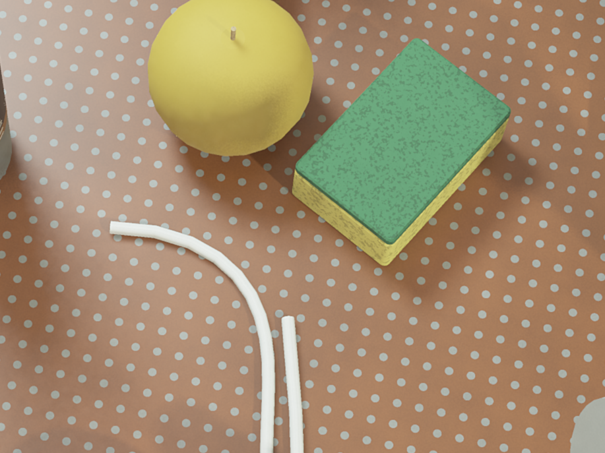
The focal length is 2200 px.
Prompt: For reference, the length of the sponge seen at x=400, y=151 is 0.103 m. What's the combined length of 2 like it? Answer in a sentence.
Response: That would be 0.206 m.

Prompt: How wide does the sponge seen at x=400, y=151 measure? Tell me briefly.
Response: 0.068 m

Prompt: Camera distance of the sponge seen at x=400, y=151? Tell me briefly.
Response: Depth: 1.103 m.

